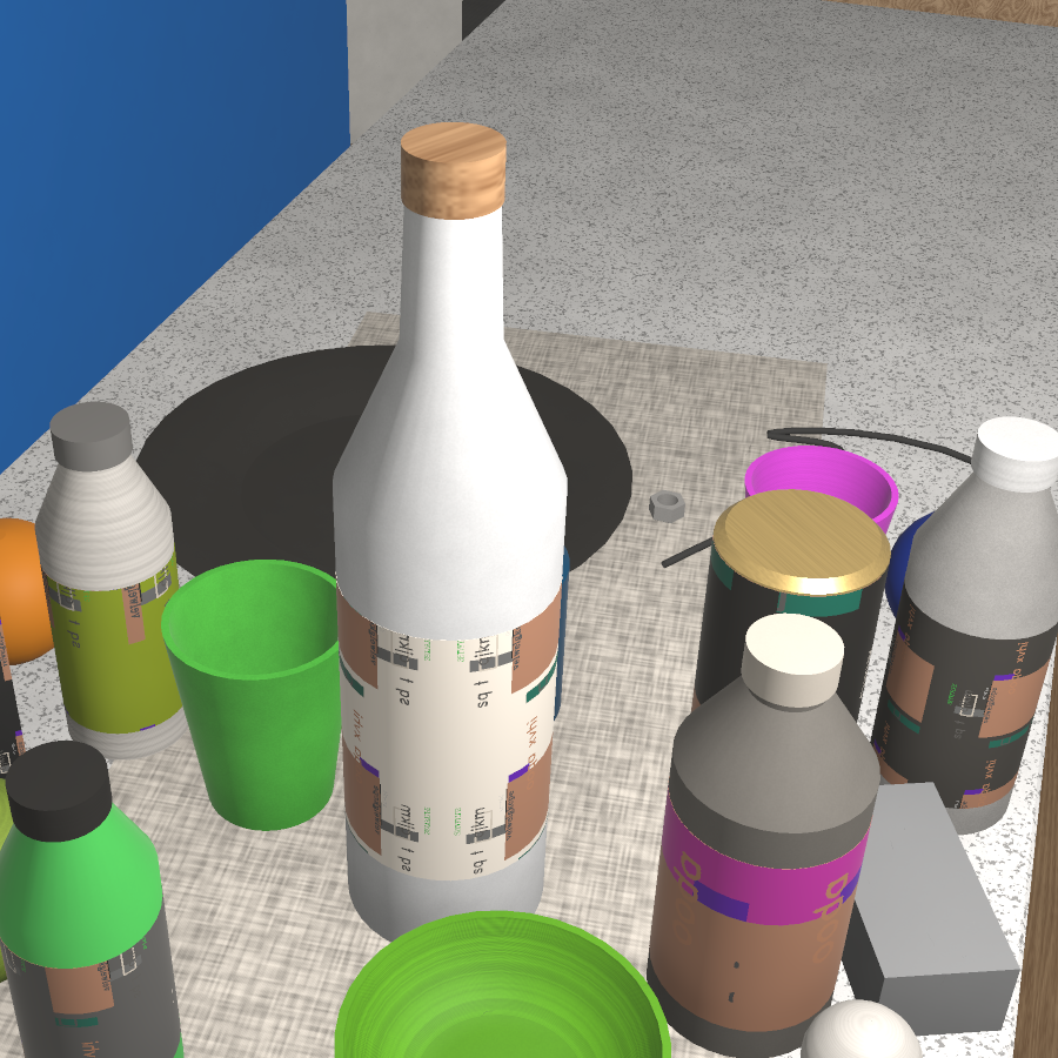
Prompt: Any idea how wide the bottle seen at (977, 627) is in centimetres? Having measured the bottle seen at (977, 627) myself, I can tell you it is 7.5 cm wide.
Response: 7.5 cm

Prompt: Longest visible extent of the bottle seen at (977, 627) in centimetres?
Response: 19.6 cm

